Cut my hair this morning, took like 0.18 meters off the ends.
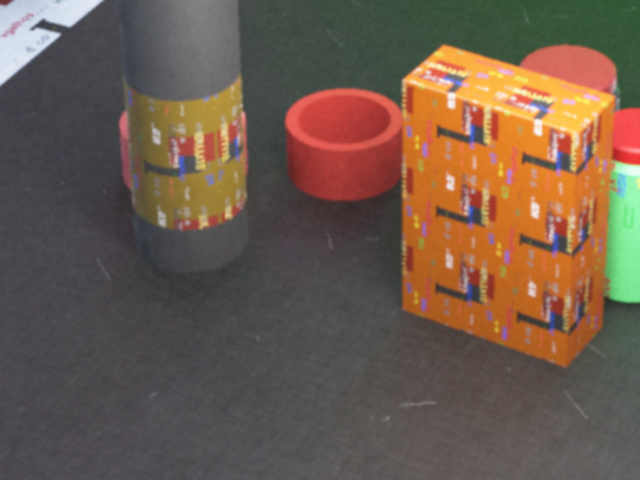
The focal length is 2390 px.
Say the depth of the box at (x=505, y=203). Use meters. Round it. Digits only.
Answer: 1.7
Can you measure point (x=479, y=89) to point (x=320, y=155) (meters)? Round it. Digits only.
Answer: 0.3
